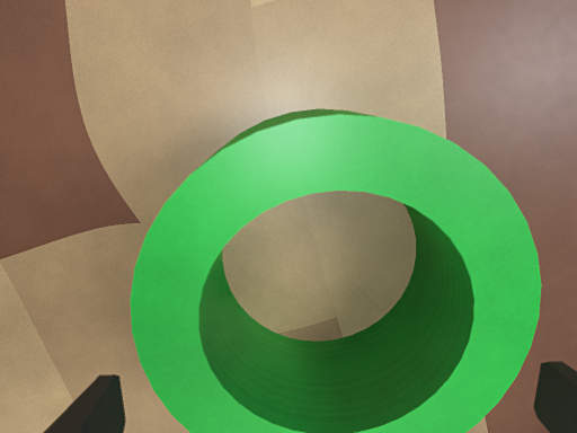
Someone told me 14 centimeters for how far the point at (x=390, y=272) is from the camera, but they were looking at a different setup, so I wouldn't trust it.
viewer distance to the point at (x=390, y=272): 15.7 centimeters
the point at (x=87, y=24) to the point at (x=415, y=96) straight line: 11.2 centimeters
